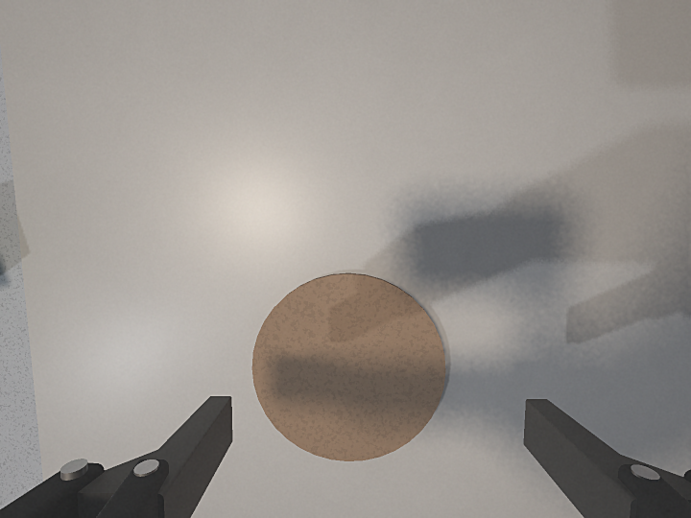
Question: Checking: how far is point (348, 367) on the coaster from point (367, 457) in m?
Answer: 0.042

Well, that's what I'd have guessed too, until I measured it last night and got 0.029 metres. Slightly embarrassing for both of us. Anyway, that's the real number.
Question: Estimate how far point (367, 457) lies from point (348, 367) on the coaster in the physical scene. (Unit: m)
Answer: 0.029

